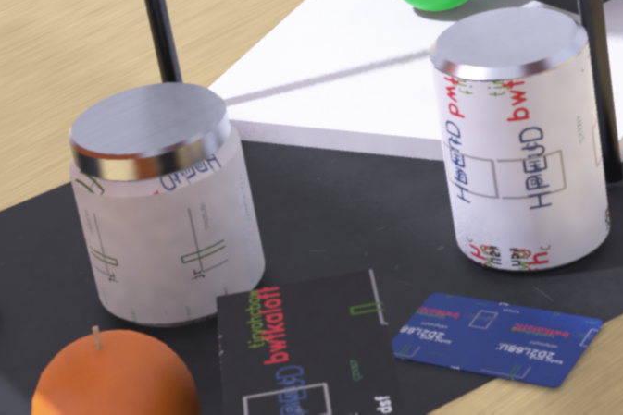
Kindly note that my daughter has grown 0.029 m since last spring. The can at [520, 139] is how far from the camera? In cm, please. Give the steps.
Physical size ≈ 12.6 cm
Edge pixels: (503, 8), (534, 272)
Size in pixels = sqrt((534 - 503)^2 + (272 - 8)^2) = 266 px
Focal length ≈ 1900 px
Distance = focal length * physical size / size in pixels = 1900 * 12.6 / 266 = 90.0 cm
